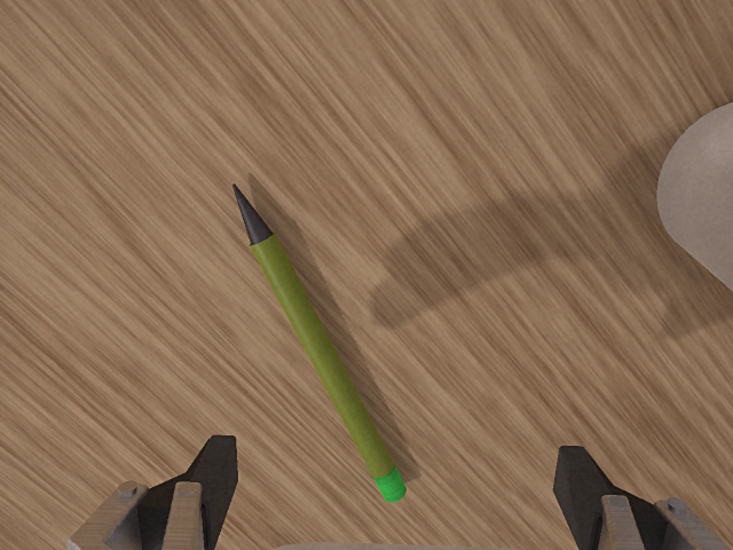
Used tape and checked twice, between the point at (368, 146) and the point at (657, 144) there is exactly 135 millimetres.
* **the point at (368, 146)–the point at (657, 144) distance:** 135 millimetres
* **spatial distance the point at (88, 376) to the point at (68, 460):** 59 millimetres
